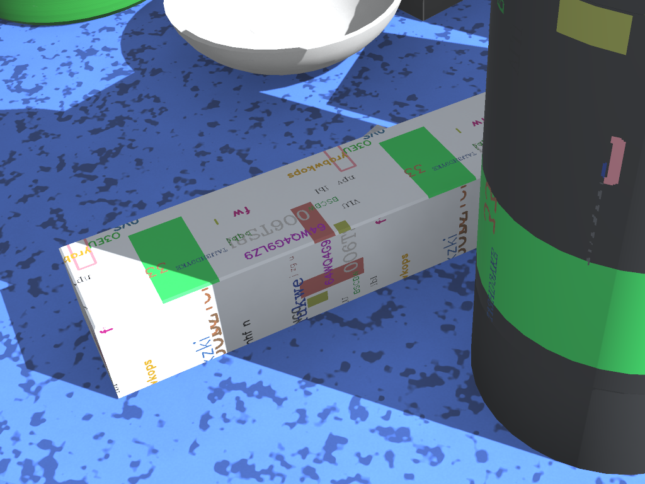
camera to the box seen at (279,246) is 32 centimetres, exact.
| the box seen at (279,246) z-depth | 32 centimetres |
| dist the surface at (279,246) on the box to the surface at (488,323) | 7.7 centimetres |
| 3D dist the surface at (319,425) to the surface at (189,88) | 21.4 centimetres |
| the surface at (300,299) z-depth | 33.5 centimetres |
